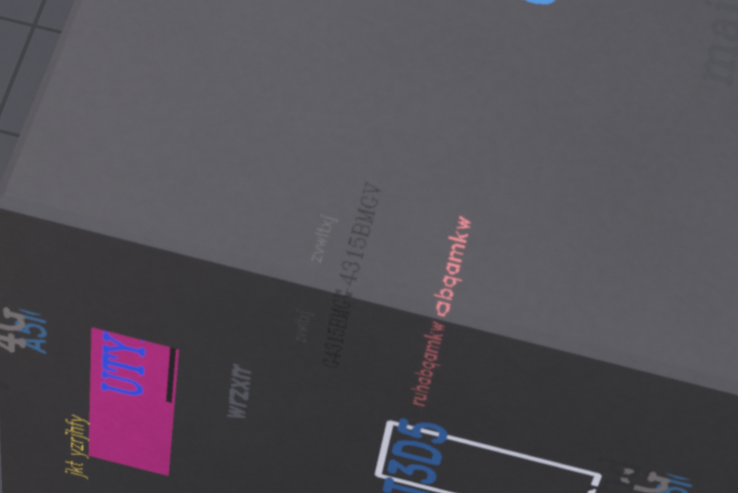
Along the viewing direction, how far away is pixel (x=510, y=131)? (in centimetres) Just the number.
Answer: 19.5
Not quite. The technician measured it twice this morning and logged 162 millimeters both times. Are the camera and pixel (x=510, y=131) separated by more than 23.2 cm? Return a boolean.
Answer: False
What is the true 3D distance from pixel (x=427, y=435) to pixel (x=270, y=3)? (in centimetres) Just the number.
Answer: 3.3
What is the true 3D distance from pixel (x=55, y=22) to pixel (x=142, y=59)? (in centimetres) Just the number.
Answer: 23.6
